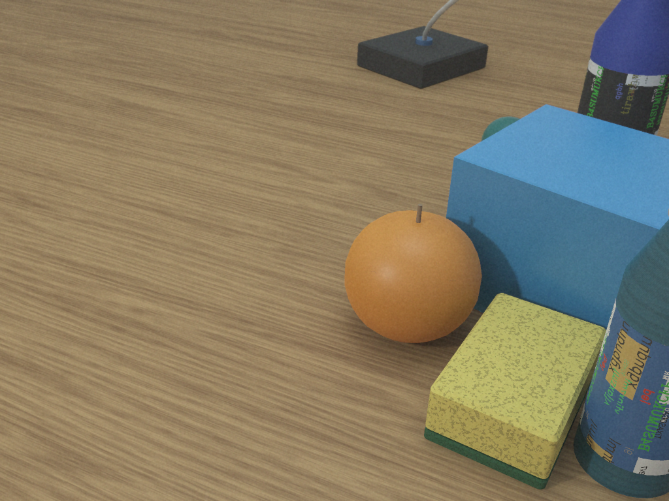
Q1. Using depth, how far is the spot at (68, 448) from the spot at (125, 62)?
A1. About 55.2 cm

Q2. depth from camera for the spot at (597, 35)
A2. About 51.5 cm

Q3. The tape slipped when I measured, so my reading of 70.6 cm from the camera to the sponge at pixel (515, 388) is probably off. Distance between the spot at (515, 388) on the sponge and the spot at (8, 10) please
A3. About 88.1 cm

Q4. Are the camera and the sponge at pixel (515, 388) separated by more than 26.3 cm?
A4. Yep

